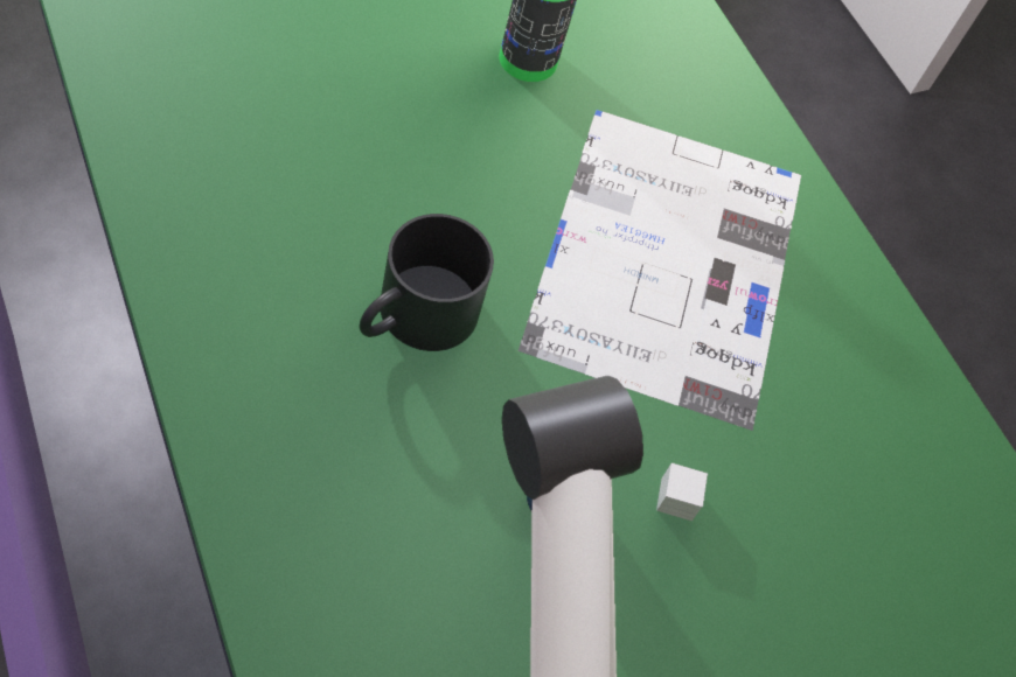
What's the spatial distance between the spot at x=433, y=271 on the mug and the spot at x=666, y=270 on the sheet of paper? 217 mm
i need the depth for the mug 1150 mm
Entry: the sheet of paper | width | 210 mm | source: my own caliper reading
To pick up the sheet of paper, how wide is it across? 210 mm
